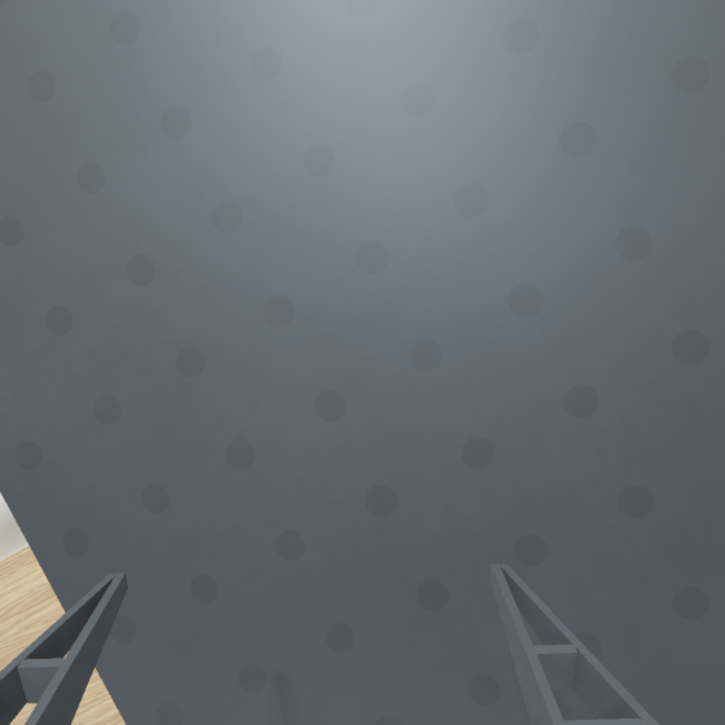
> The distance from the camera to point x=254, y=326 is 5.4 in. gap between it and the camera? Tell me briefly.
5.4 in, as you mentioned.
